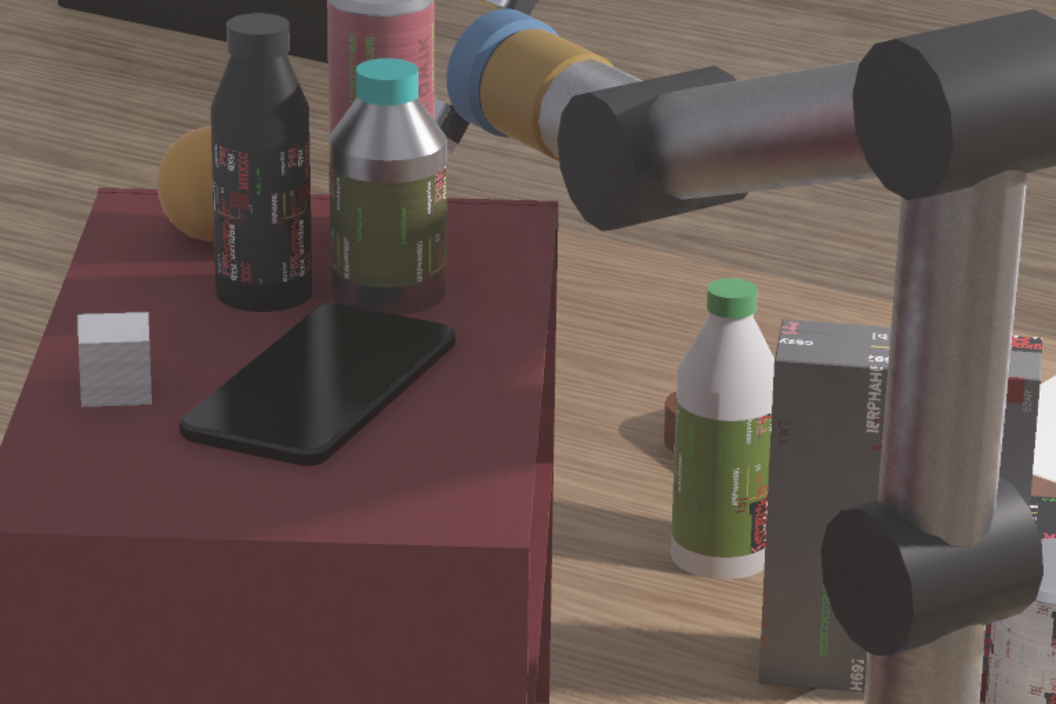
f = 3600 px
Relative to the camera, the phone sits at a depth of 1.68 metres.
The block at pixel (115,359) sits 1.66 metres from the camera.
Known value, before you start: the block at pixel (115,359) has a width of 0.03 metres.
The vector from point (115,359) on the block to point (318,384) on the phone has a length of 0.09 metres.
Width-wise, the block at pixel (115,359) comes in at 0.03 metres.
